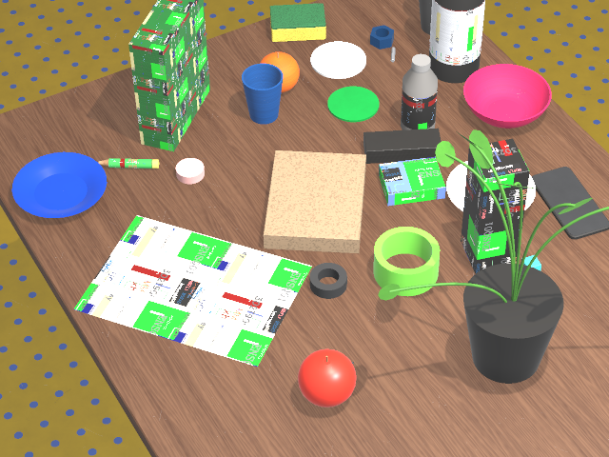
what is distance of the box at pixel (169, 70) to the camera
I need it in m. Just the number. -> 2.36
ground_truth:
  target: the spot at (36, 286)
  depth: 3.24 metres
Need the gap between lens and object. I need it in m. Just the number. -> 3.24
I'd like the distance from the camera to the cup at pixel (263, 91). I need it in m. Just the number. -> 2.45
